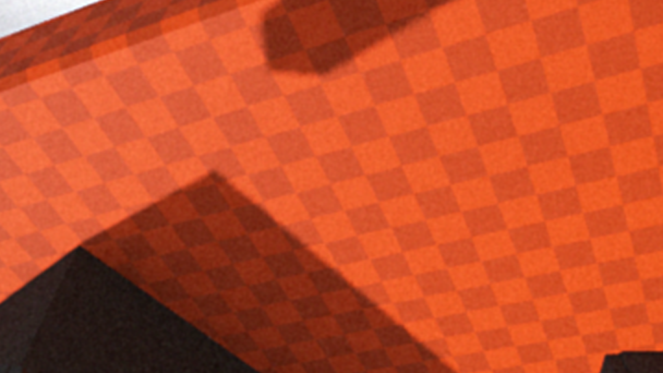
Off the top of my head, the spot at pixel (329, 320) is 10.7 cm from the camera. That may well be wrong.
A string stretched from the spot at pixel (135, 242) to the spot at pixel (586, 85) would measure 11 cm.
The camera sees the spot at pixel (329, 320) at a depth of 19.7 cm.
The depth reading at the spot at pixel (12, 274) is 19.6 cm.
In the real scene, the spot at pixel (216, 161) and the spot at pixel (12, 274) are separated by 7.3 cm, point to point.
